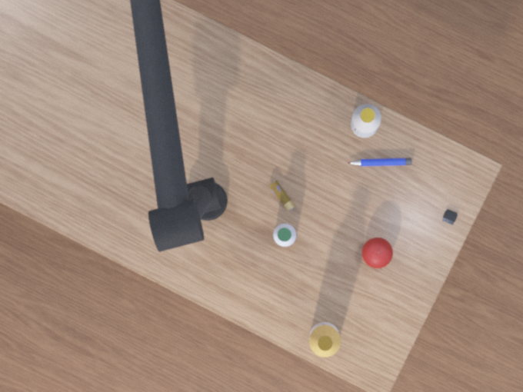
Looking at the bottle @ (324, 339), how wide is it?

~0.06 m.

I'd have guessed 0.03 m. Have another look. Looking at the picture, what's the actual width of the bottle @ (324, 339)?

~0.06 m.

